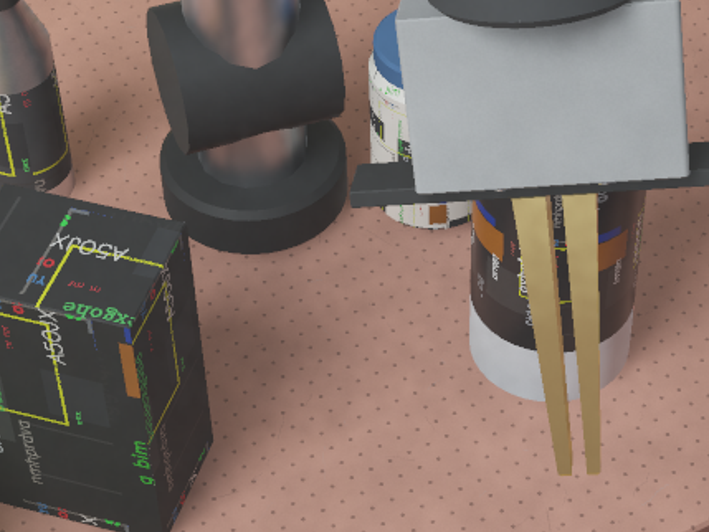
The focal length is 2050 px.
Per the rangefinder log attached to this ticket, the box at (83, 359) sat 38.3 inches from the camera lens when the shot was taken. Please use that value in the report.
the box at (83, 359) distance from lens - 38.3 inches.
